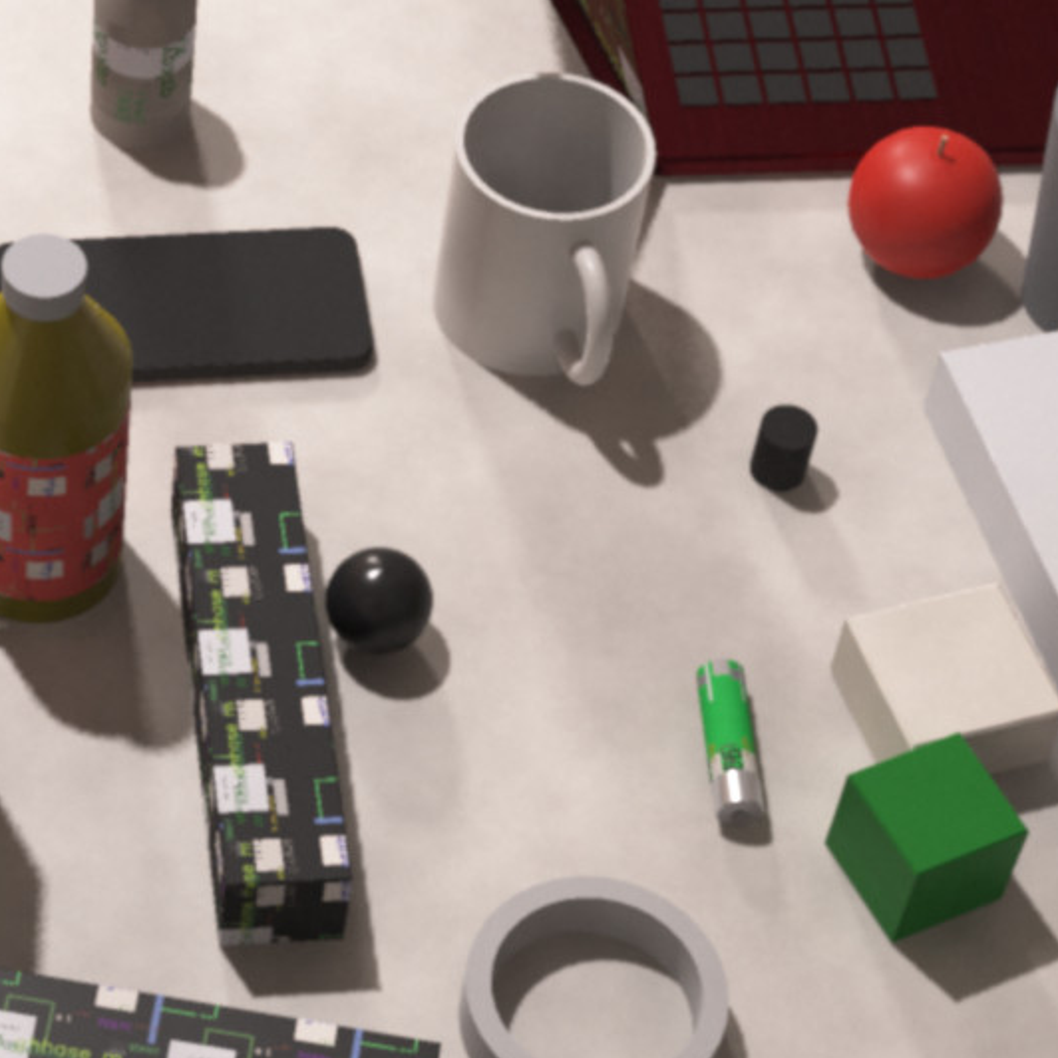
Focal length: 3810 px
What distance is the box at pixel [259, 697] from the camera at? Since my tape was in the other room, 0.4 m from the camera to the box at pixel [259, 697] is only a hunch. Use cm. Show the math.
Actual span: about 5.0 cm
Edges: (191, 700), (326, 685)
Span in the image = sqrt((326 - 191)^2 + (700 - 685)^2) = 136 px
Distance from the camera = focal length * actual span / span in the image = 3810 * 5.0 / 136 = 140.1 cm
